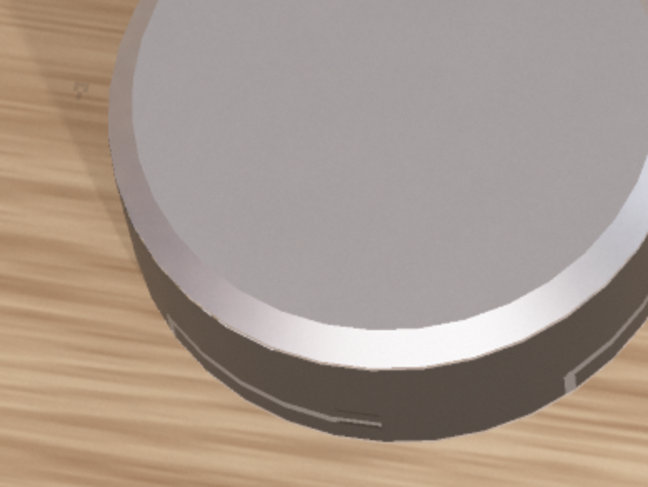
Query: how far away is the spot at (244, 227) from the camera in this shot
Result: Depth: 727mm.
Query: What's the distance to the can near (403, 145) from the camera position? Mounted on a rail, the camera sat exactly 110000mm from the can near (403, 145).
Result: That 110000mm doesn't fit this picture. I'd estimate 731mm.
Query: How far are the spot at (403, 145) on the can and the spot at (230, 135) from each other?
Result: My estimate is 25mm.
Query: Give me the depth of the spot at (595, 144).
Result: Its depth is about 728mm.
